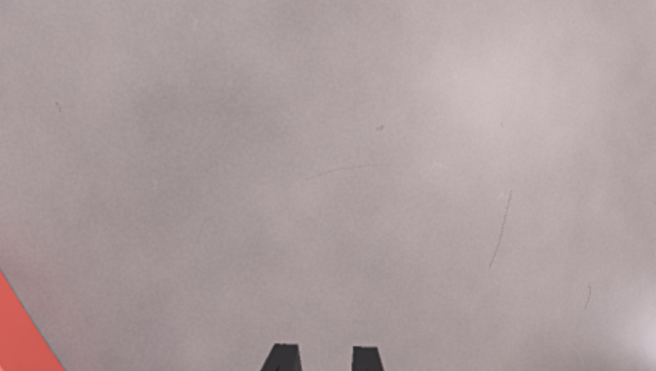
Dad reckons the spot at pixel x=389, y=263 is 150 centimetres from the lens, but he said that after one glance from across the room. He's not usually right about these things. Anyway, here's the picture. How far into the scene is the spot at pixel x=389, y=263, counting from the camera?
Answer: 18 centimetres
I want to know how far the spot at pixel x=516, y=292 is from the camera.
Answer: 19 centimetres
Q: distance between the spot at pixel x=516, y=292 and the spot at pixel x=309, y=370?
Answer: 7 centimetres
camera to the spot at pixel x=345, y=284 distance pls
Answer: 17 centimetres
